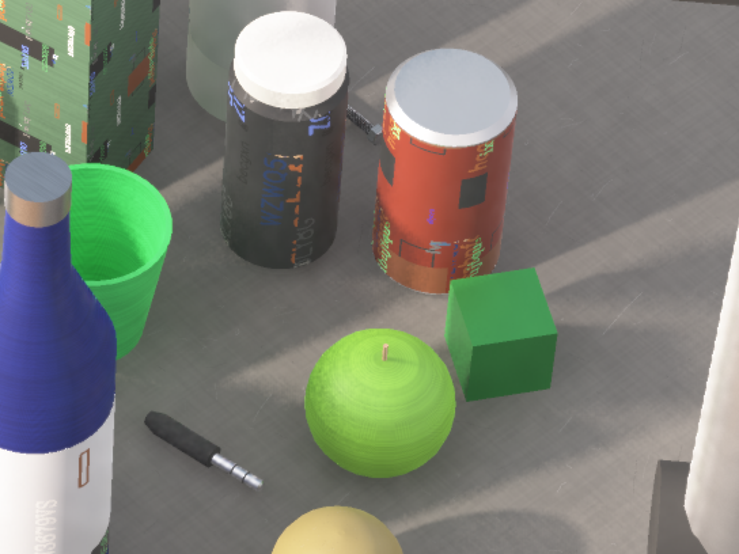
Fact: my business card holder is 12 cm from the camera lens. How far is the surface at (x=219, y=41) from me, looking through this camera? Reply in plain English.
286 cm, roughly.
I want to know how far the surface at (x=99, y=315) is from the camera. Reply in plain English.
The depth is 255 cm.
